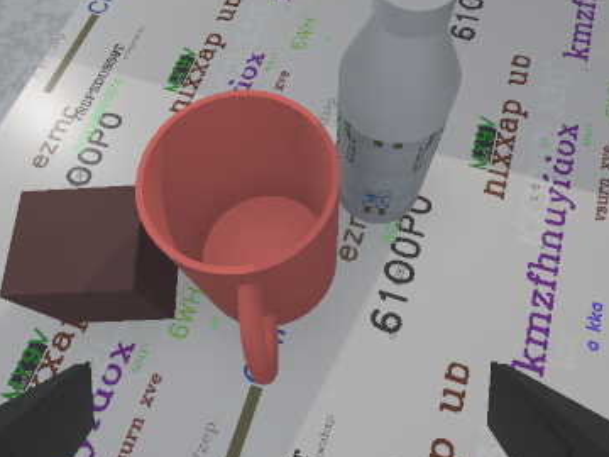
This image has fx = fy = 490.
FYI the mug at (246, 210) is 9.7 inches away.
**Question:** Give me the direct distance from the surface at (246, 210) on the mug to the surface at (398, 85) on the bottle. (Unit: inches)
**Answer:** 4.6

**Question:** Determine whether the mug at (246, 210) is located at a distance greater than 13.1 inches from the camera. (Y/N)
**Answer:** N.

